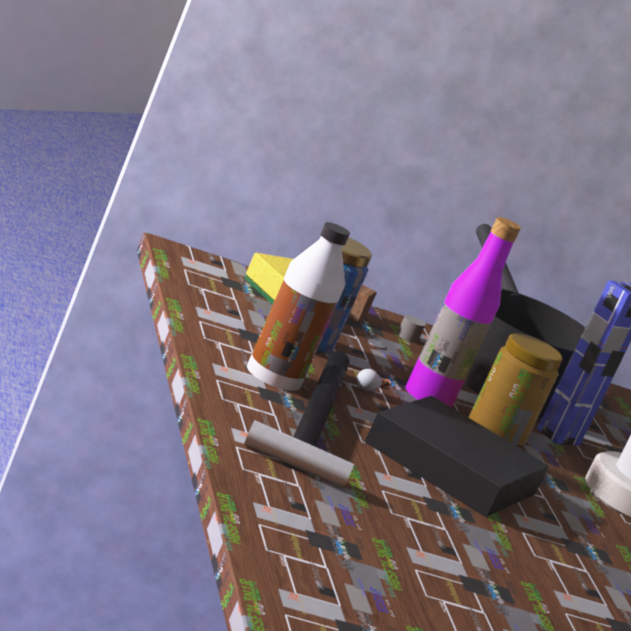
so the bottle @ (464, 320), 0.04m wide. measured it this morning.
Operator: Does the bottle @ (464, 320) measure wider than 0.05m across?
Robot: No.
